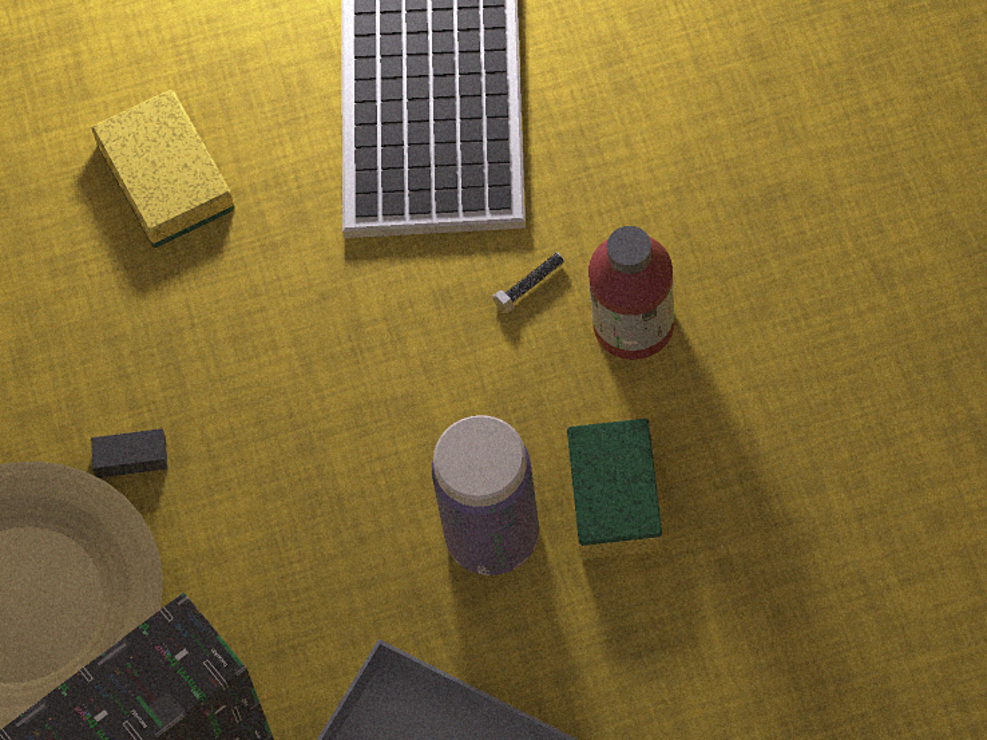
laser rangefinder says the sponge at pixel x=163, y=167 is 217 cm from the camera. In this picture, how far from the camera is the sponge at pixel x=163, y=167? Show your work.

Distance ≈ 217.0 cm (given)
Answer: 217.0 cm
